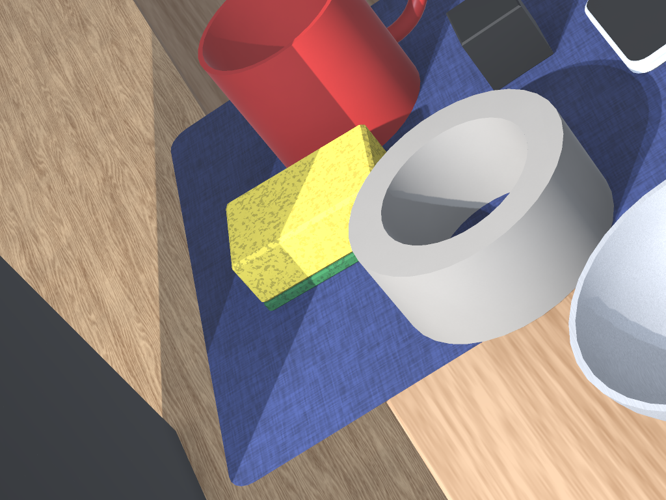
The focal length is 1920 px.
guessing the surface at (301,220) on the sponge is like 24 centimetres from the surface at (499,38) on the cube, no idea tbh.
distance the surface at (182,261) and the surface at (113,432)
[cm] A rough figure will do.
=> 57
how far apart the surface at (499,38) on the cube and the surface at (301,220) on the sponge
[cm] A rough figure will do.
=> 14
